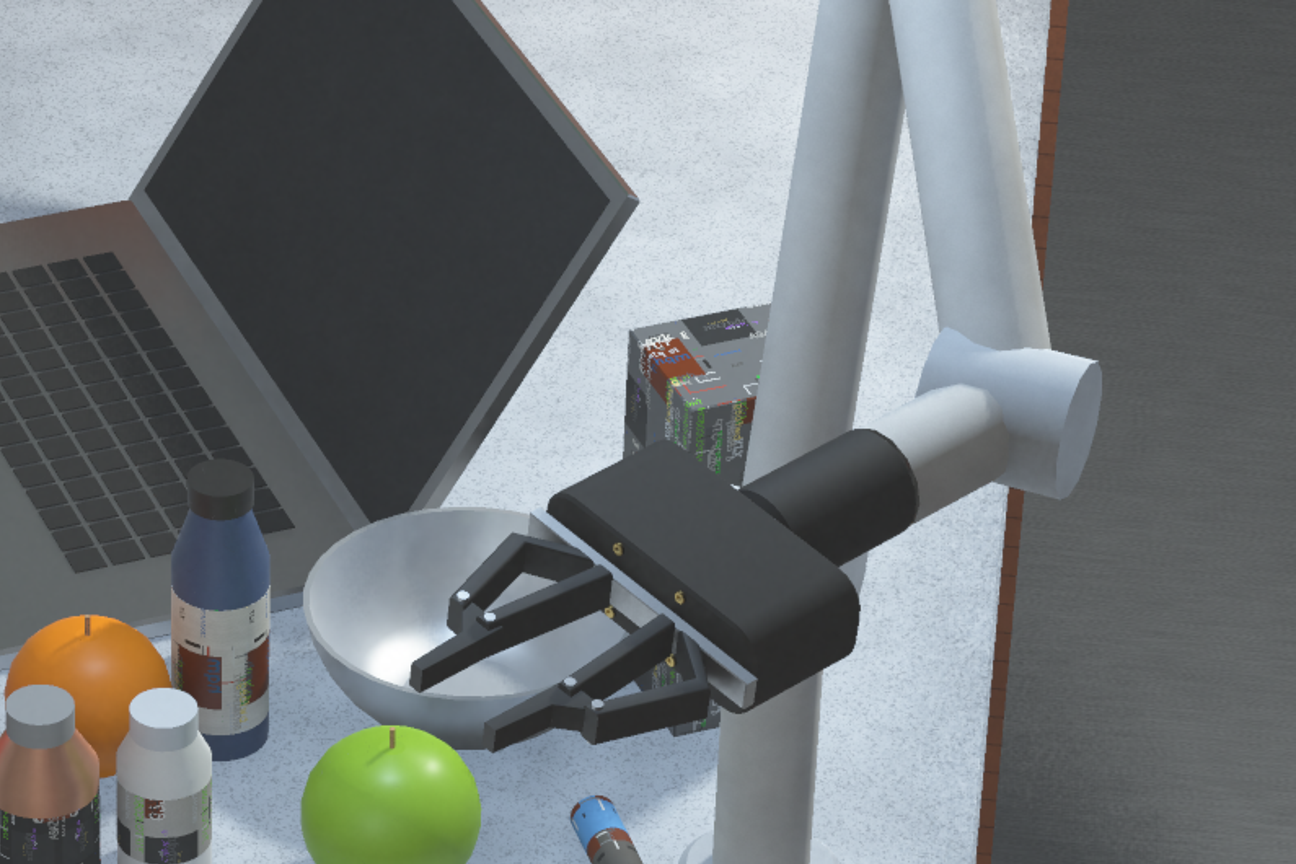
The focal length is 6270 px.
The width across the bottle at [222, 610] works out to 0.04 m.
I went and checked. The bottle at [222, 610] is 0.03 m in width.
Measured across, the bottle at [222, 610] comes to 0.03 m.
